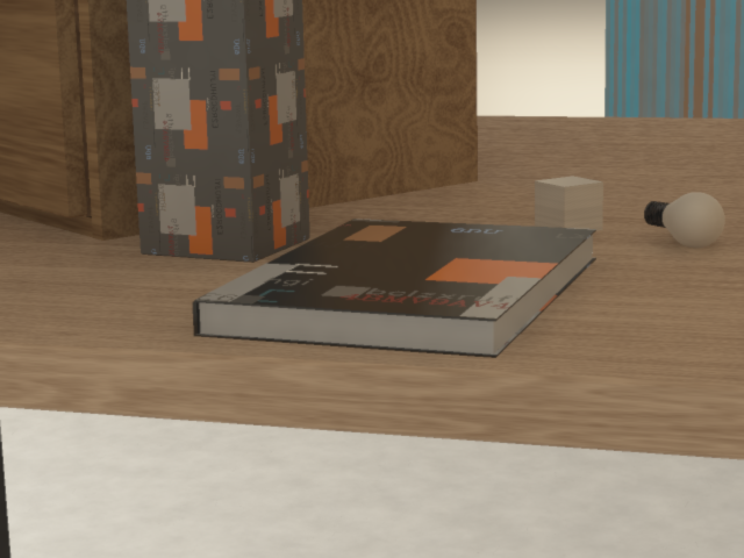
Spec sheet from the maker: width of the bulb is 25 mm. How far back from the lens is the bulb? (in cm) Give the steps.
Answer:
True size ~ 2.5 cm (as stated)
Endpoints: (661, 227), (723, 214)
Size in pixels = sqrt((723 - 661)**2 + (227 - 214)**2) = 63 px
Focal length ~ 1560 px
Depth = focal length * true size / size in pixels = 1560 * 2.5 / 63 = 61.9 cm
